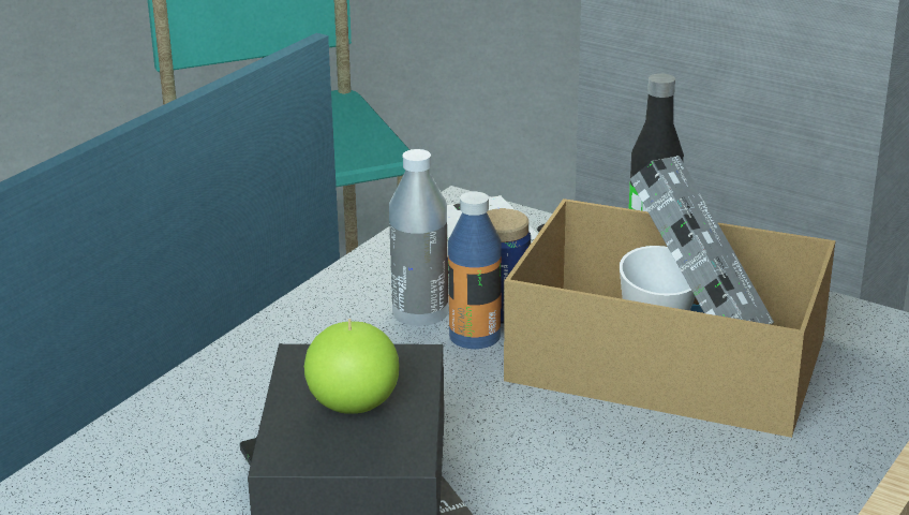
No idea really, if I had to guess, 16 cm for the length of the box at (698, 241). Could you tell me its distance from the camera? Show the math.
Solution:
True size ≈ 18.4 cm
Edges: (650, 161), (740, 319)
Size in the image = sqrt((740 - 650)^2 + (319 - 161)^2) = 182 px
Focal length ≈ 1530 px
Distance = focal length * true size / size in the image = 1530 * 18.4 / 182 = 154.7 cm
